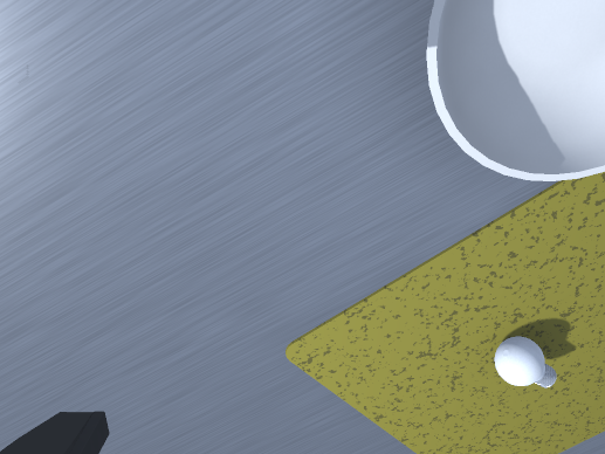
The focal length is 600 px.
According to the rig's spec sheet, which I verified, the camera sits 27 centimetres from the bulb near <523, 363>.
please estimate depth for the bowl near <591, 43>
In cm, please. 19
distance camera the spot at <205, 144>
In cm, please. 20.1
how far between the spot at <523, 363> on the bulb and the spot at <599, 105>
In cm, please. 12.7
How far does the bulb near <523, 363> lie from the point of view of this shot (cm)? 27
